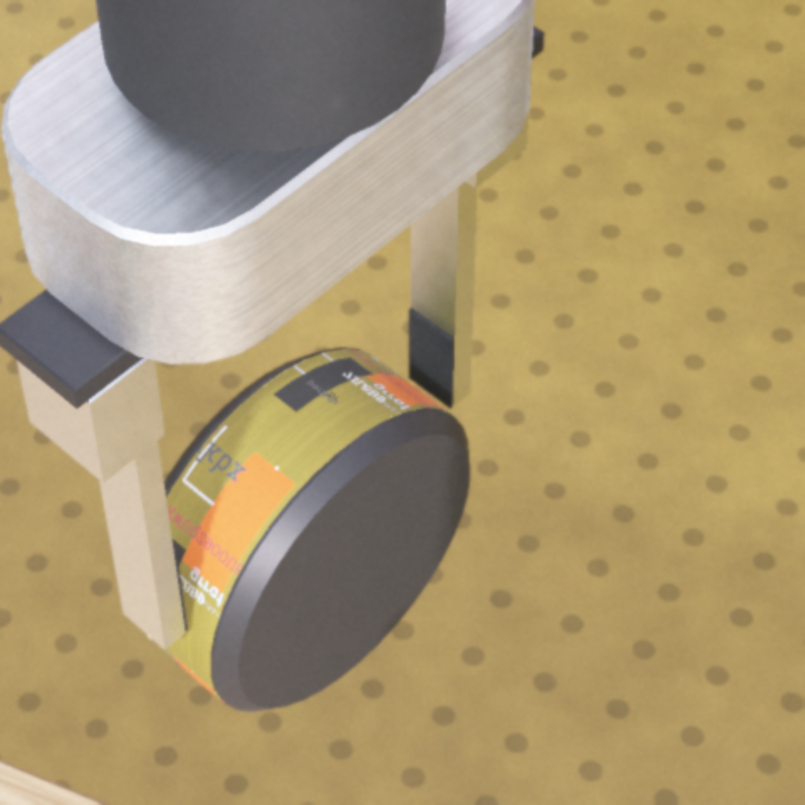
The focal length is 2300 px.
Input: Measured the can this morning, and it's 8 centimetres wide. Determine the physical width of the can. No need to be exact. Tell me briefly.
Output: 8 centimetres wide.
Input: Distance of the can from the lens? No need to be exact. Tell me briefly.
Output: The camera is 48 centimetres from the can.
